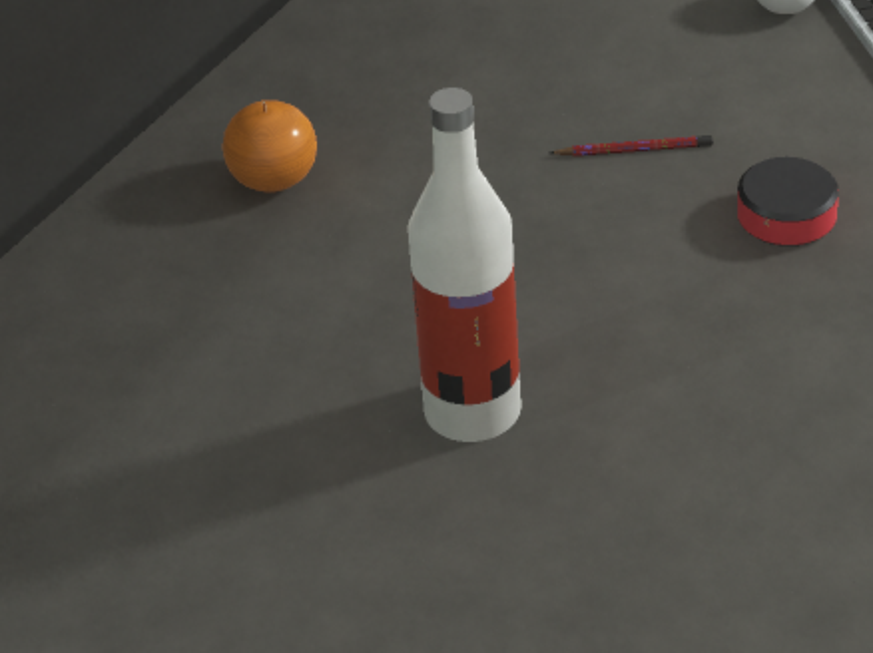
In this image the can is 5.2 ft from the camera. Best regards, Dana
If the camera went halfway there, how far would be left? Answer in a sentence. That comes to 2.6 ft.
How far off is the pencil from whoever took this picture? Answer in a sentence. Measured from the camera, the pencil is 5.5 ft away.
